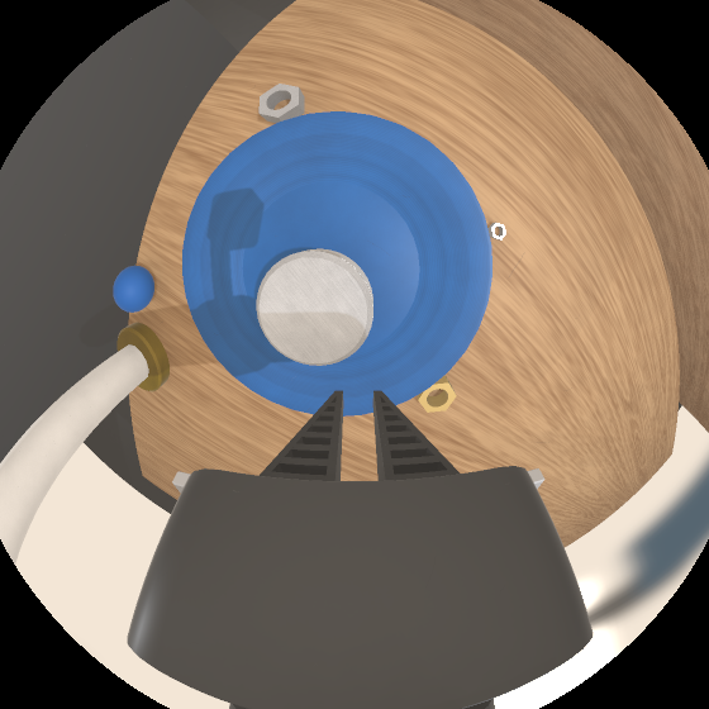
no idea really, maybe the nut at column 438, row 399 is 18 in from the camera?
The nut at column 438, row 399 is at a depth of 9 in.
